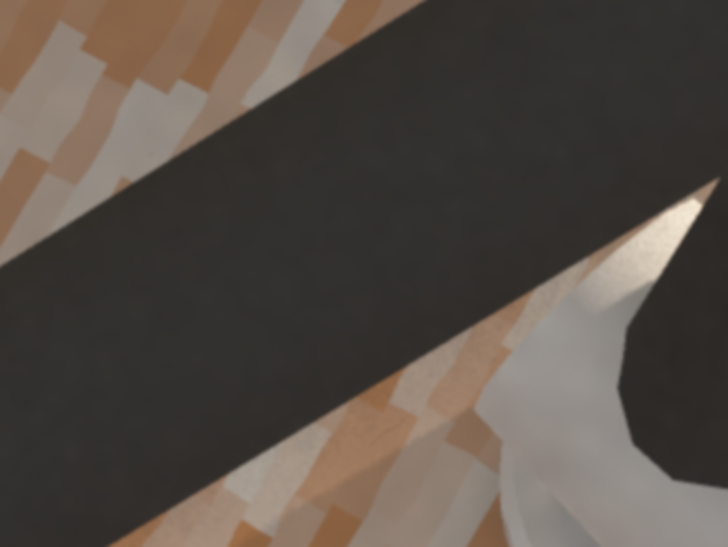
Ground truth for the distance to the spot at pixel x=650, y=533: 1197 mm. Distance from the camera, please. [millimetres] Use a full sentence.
The camera depth at the spot at pixel x=650, y=533 is 1197 mm.
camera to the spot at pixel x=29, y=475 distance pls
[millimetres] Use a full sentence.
The camera depth at the spot at pixel x=29, y=475 is 944 mm.
